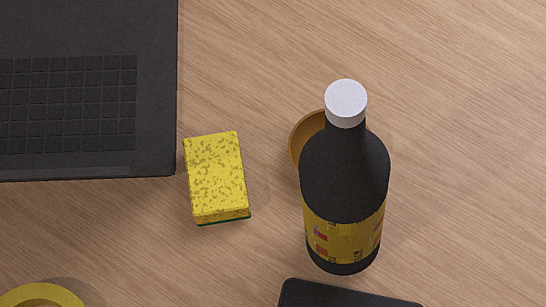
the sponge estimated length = 9.2 cm.
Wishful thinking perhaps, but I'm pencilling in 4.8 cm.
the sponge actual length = 9.2 cm.
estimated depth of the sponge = 88.8 cm.
